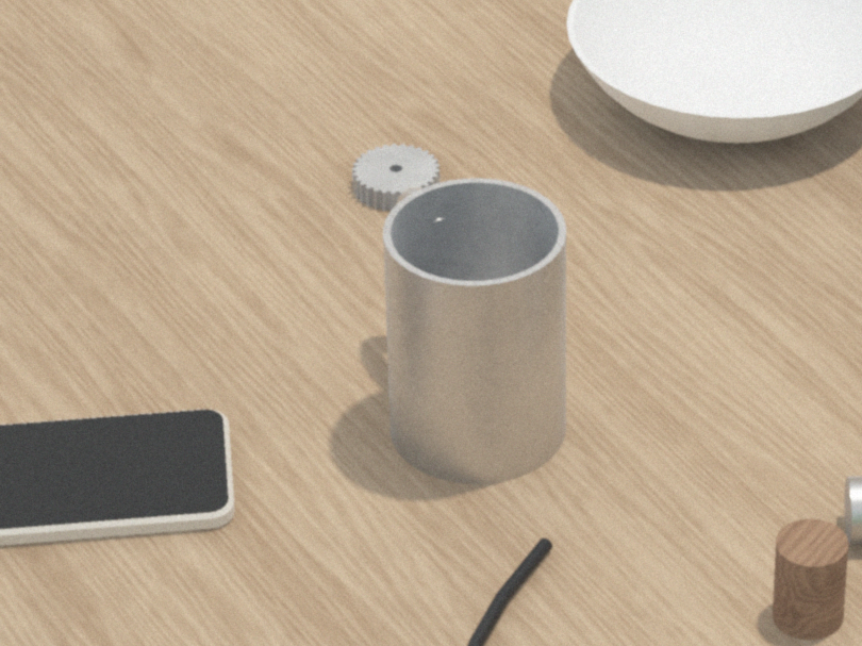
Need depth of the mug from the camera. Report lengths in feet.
~4.5 feet
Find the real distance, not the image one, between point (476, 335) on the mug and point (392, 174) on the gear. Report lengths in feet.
~0.7 feet
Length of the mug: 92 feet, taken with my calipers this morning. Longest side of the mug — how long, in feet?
About 0.4 feet, going by the photo. Is 92 feet a typo?
